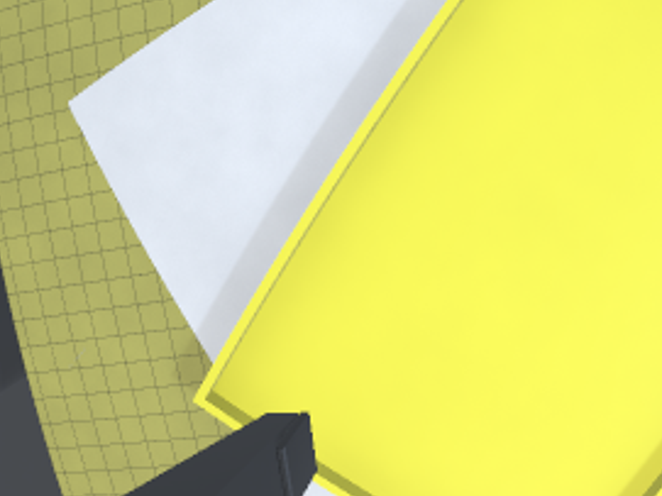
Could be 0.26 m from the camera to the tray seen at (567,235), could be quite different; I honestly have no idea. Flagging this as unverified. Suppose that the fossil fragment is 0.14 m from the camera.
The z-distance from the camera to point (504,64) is 0.35 m.
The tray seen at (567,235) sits 0.35 m from the camera.
